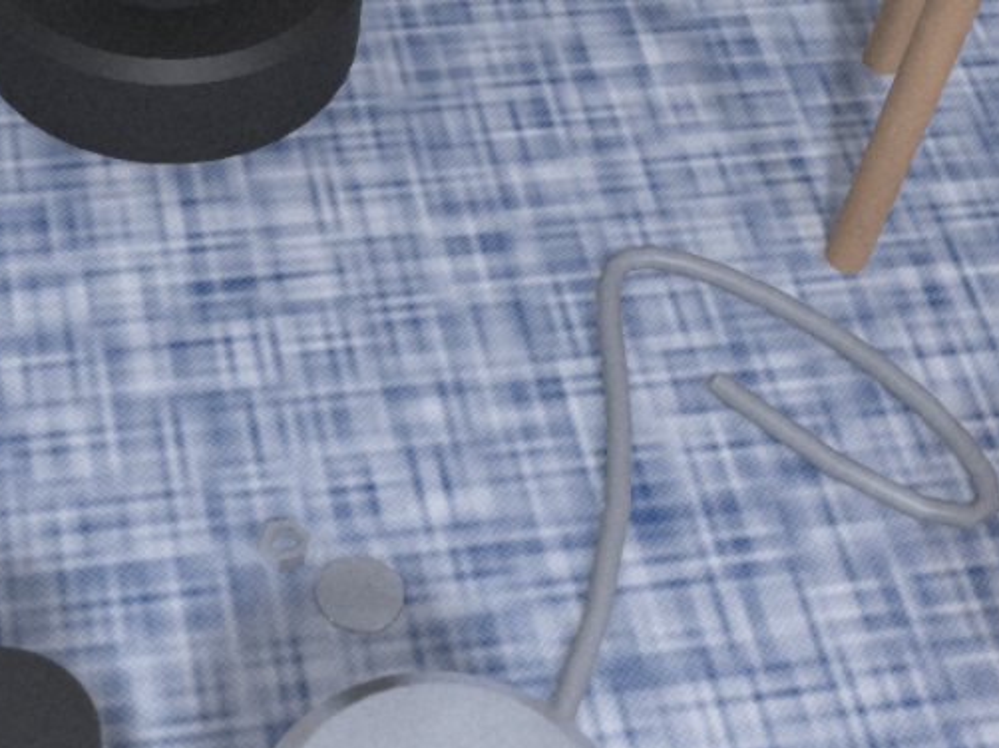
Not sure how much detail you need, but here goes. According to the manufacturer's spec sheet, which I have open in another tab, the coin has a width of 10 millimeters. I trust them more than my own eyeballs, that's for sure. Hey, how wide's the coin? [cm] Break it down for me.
Physical size ≈ 1.0 cm (as stated)
There's nothing to calculate: the width is 1.0 cm.
